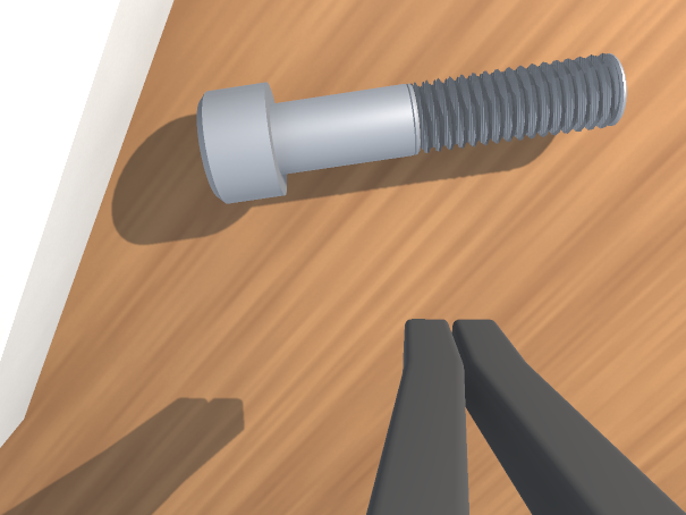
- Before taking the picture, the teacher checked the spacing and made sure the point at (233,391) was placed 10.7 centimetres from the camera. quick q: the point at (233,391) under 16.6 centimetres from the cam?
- yes
